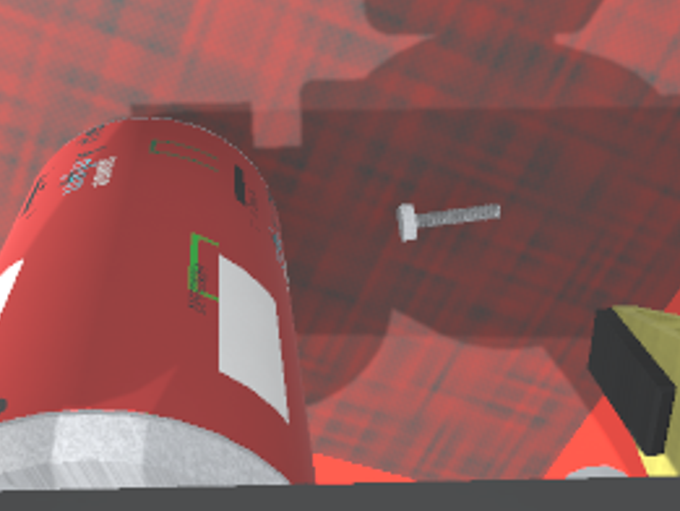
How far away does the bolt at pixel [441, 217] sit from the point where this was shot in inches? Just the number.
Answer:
8.8
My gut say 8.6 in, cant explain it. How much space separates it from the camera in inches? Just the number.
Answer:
8.8
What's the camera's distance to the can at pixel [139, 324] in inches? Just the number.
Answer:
4.8
